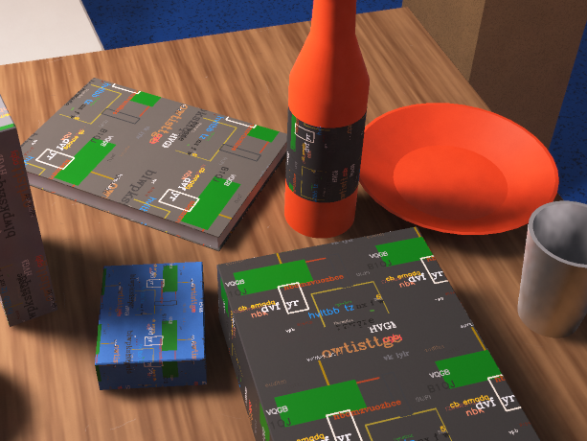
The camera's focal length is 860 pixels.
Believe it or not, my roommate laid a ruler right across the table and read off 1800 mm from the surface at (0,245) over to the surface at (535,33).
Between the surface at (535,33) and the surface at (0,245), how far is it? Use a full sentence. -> Taking depth into account, the surface at (0,245) and the surface at (535,33) are 1800 mm apart.
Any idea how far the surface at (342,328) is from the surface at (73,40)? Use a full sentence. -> A straight line from the surface at (342,328) to the surface at (73,40) would be 1737 mm long.
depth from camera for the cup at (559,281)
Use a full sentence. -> The camera depth at the cup at (559,281) is 815 mm.
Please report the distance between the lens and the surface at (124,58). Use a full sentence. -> The distance from the camera to the surface at (124,58) is 1221 mm.
